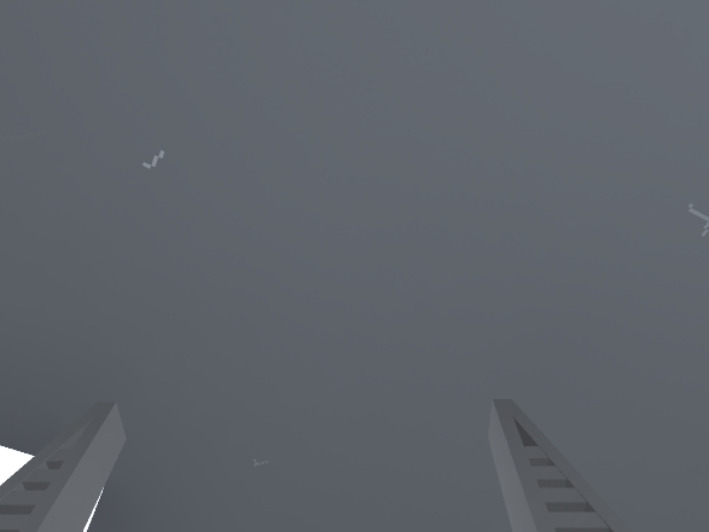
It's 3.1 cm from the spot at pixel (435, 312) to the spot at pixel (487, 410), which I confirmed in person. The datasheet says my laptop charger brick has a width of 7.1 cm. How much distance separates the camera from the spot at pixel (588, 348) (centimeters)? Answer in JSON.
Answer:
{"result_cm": 12.4}
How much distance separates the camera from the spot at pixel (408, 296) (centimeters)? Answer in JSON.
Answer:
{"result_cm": 11.8}
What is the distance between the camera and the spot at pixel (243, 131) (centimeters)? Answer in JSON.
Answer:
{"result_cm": 10.1}
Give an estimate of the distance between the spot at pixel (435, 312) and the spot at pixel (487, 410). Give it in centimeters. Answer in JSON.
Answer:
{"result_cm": 3.1}
